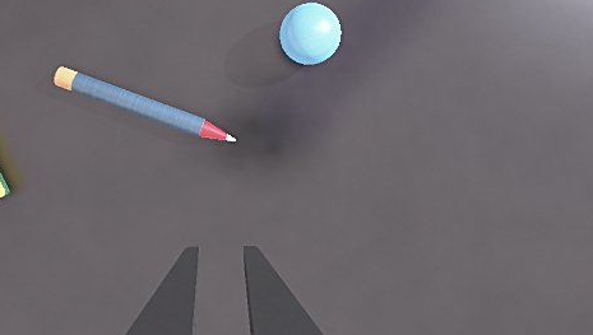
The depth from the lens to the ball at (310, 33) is 35.5 centimeters.
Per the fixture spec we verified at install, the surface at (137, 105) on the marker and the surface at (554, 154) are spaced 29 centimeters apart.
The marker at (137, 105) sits 37.7 centimeters from the camera.
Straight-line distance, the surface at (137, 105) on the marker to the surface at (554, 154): 29 centimeters.
